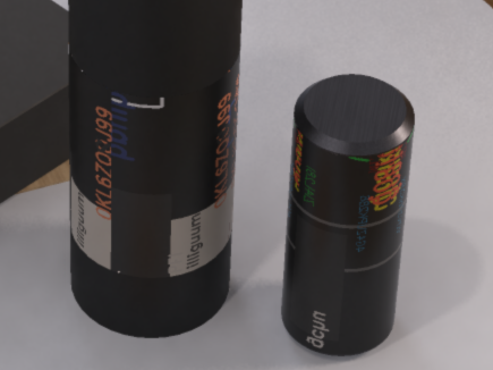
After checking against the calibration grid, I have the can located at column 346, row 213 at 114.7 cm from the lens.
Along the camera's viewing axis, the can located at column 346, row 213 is 114.7 cm out.
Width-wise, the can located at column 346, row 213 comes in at 4.9 cm.
